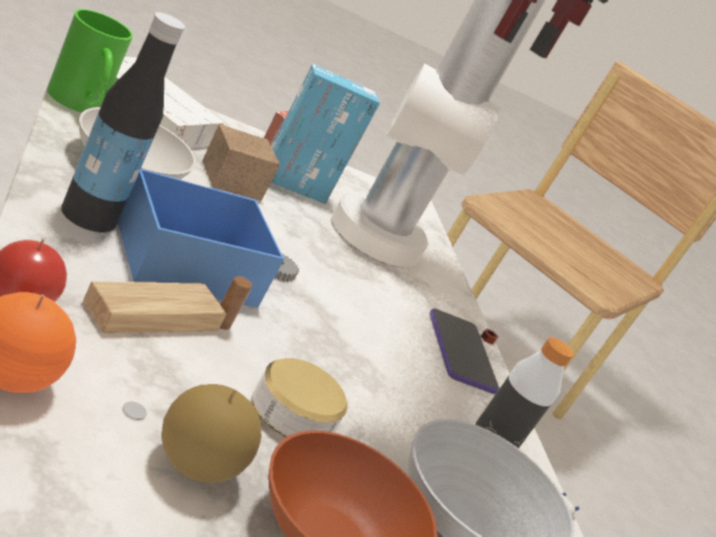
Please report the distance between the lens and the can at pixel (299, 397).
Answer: Approx. 84.8 centimeters.
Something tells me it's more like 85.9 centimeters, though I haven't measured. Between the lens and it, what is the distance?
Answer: Approx. 84.8 centimeters.
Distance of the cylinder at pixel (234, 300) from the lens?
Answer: Approx. 93.1 centimeters.
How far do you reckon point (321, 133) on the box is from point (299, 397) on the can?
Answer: Approx. 52.6 centimeters.
